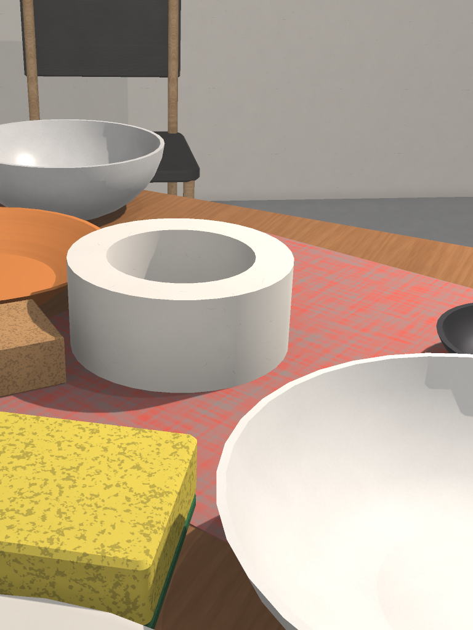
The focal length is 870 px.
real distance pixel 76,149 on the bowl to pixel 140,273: 26 centimetres
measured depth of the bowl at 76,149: 70.4 centimetres
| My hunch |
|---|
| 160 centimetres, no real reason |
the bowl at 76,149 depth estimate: 70.4 centimetres
